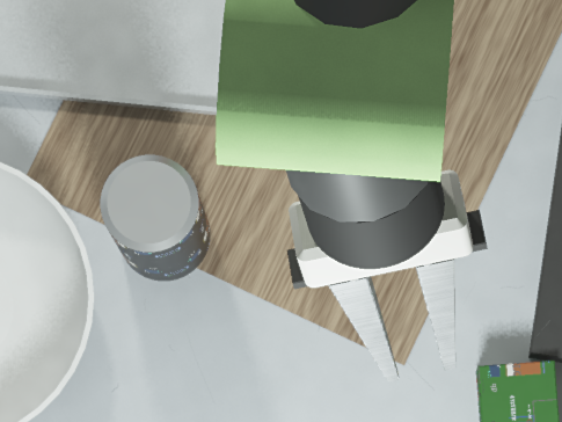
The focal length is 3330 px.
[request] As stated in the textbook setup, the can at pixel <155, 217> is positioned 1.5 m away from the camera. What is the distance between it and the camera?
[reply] 1.5 m.
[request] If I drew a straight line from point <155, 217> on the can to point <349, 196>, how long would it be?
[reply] ~0.33 m.
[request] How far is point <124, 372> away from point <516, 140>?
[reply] ~0.22 m.
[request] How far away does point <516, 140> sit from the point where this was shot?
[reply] ~1.61 m.
